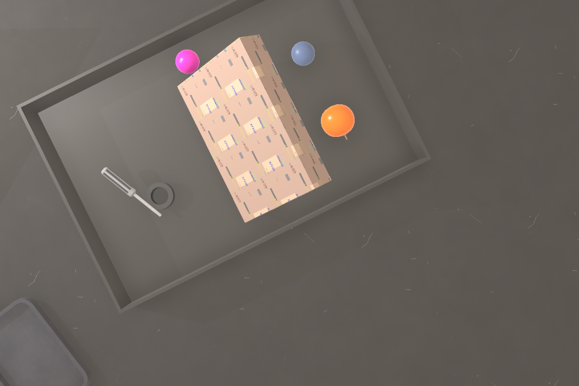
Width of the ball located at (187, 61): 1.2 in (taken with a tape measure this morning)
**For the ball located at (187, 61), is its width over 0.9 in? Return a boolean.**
true

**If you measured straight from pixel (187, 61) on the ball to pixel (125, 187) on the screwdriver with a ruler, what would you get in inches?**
7.2

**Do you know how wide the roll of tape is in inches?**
1.5

